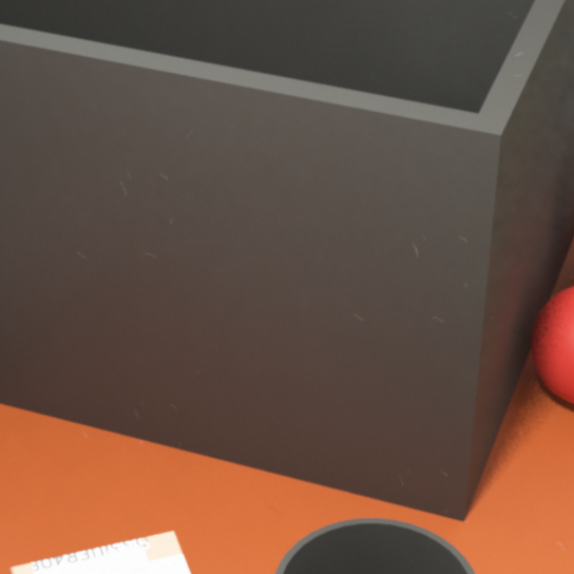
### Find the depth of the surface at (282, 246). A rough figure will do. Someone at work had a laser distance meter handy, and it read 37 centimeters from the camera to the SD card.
The depth is 81 centimeters.

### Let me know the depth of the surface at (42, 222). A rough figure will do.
85 centimeters or so.

